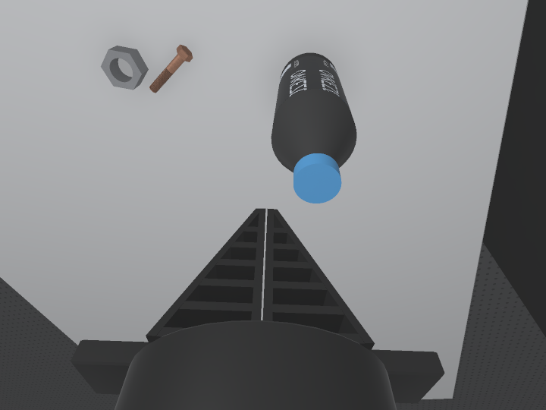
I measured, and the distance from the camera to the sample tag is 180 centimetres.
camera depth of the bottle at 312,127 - 21.7 centimetres
